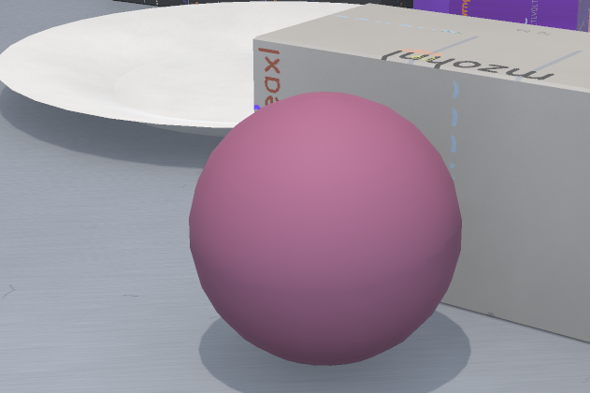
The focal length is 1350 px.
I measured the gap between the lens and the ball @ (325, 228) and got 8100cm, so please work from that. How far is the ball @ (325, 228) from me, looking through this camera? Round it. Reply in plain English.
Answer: Roughly 30cm. The 8100cm figure must have the wrong number or unit.
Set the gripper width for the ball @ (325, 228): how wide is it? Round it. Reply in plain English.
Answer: 6cm, roughly.
